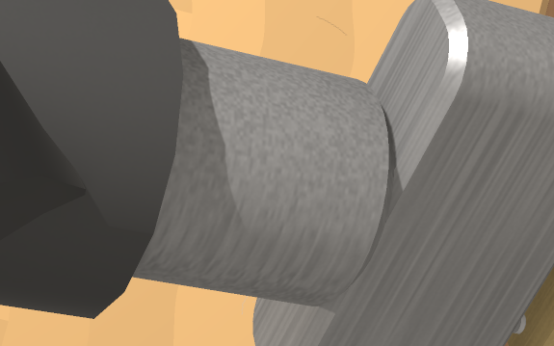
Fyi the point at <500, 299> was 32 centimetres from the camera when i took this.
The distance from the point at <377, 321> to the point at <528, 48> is 5.7 centimetres.
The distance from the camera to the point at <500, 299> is 32 centimetres.
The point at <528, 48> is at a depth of 29.4 centimetres.
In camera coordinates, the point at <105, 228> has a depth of 26.9 centimetres.
